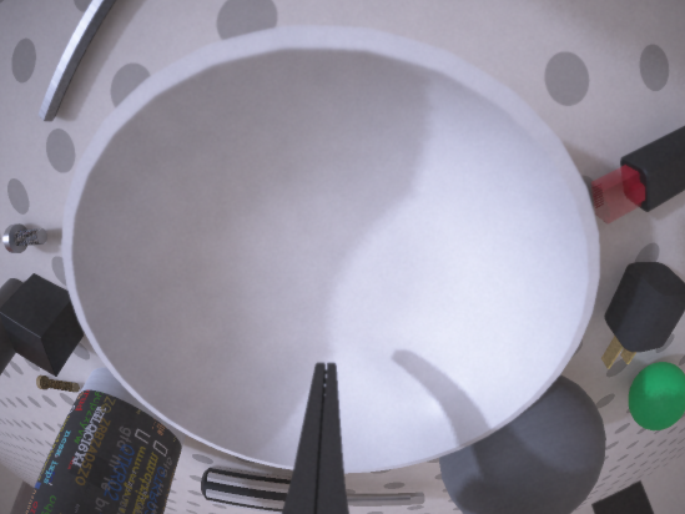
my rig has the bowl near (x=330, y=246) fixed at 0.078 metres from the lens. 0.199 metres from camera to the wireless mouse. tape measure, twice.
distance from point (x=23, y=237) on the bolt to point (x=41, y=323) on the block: 0.028 metres.
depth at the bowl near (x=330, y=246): 0.078 metres.
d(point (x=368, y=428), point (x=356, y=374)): 0.017 metres.
